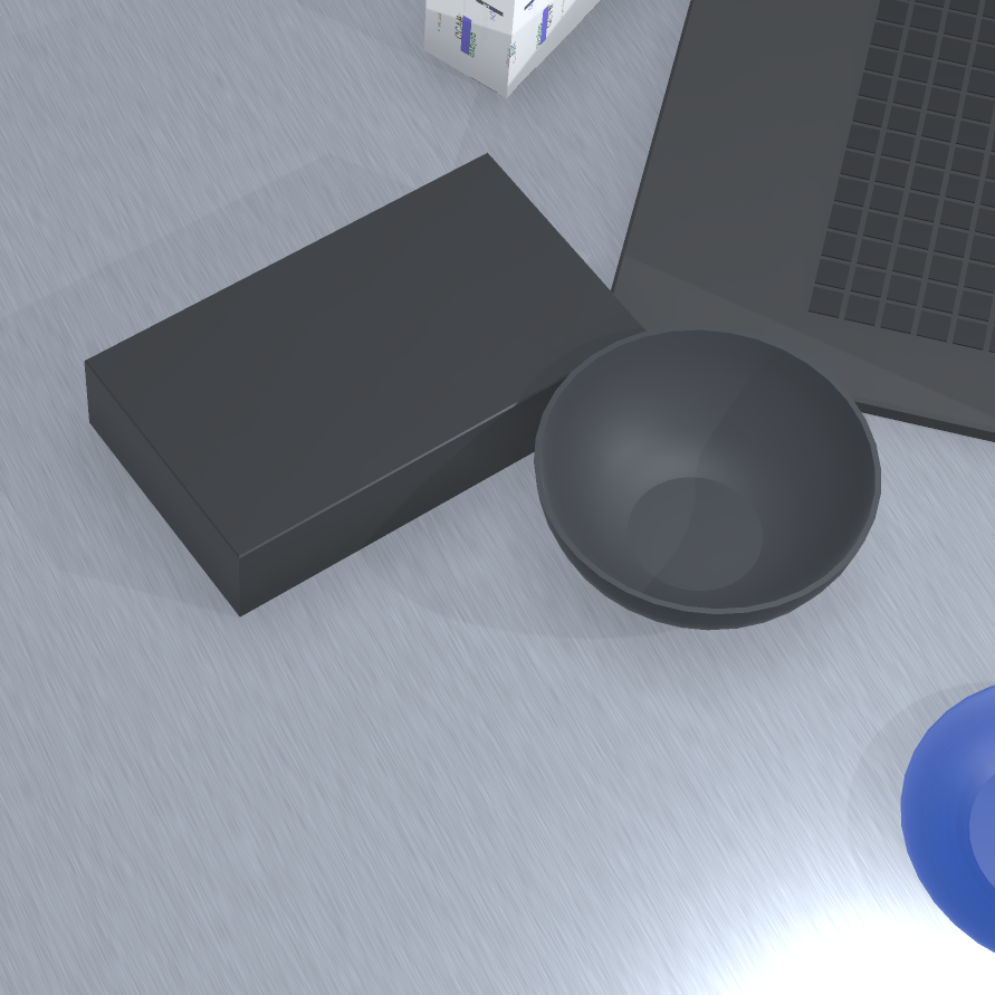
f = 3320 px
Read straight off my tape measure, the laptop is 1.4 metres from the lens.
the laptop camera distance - 1.4 metres.
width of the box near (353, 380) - 0.1 metres.
